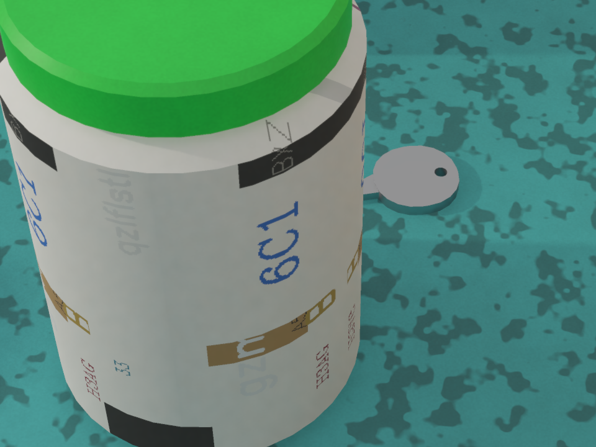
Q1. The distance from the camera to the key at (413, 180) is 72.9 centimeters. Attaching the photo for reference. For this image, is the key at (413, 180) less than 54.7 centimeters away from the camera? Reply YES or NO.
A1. NO

